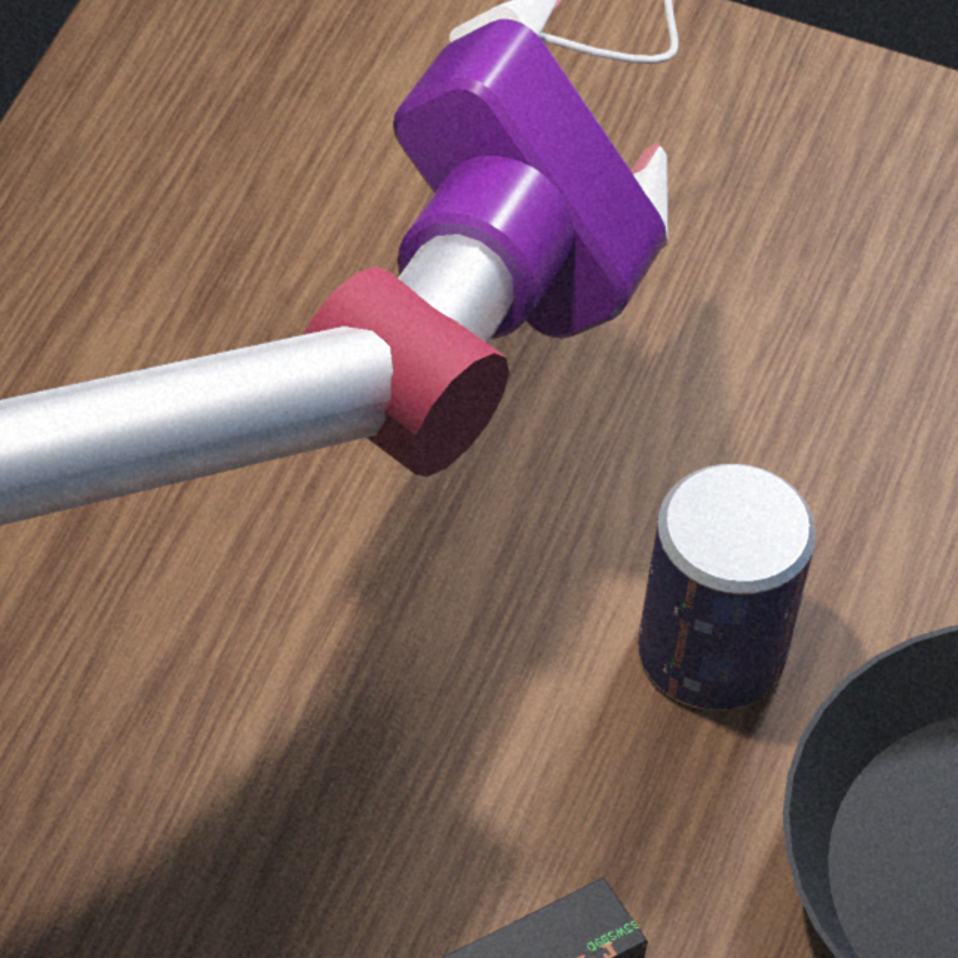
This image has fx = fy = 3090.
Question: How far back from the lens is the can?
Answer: 1.42 m

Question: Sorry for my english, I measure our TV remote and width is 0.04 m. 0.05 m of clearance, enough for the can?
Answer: nope

